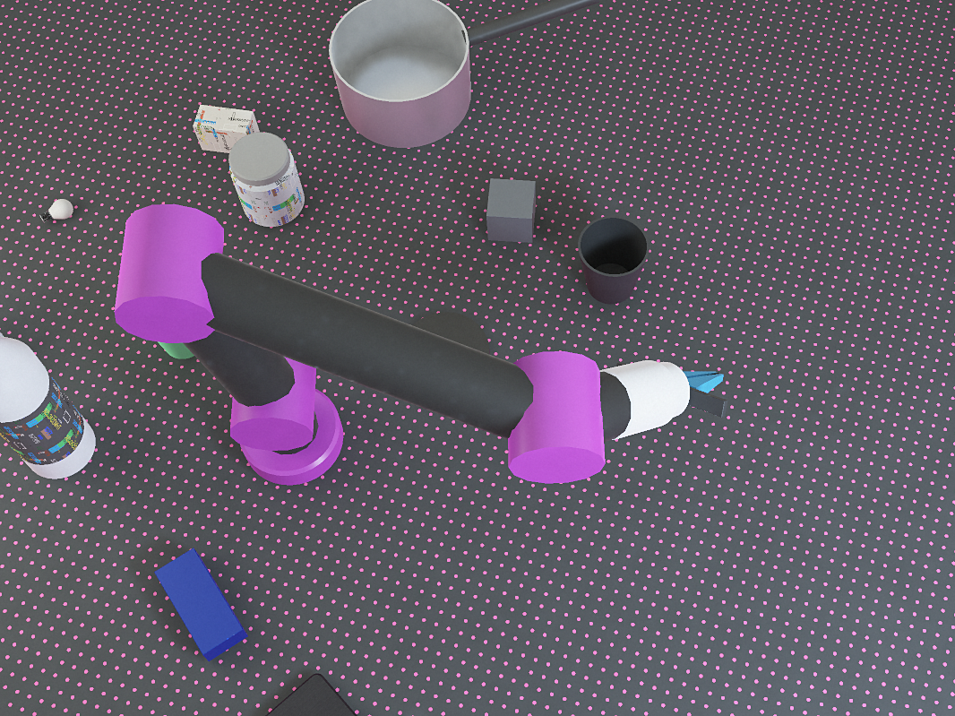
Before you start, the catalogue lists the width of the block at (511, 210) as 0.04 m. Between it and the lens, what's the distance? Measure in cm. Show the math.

Real size ≈ 4.0 cm (from the question)
Edge pixels: (487, 209), (534, 212)
Size in pixels = √((534 - 487)² + (212 - 209)²) = 47 px
Focal length ≈ 1300 px
Distance from the camera = focal length × real size / size in pixels = 1300 × 4.0 / 47 = 110.6 cm
